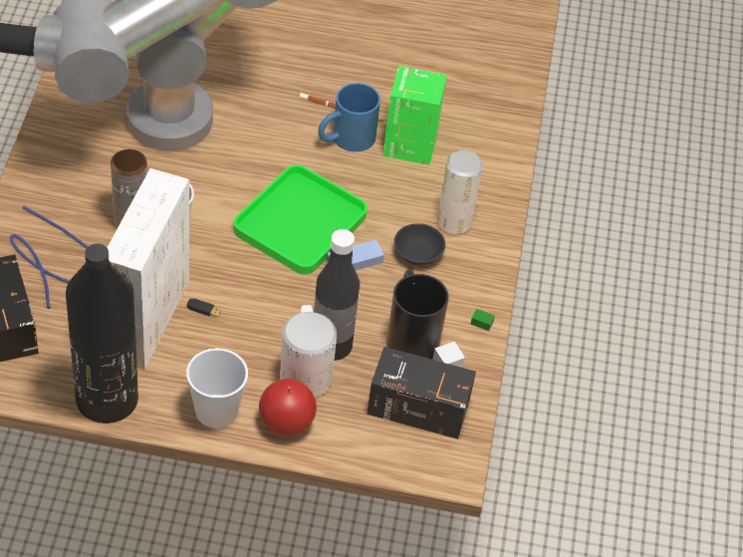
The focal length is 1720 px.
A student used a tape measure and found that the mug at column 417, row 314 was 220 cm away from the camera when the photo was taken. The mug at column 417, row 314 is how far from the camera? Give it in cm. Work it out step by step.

Distance from the camera ≈ 220.0 cm (as stated)
So the depth is 220.0 cm.
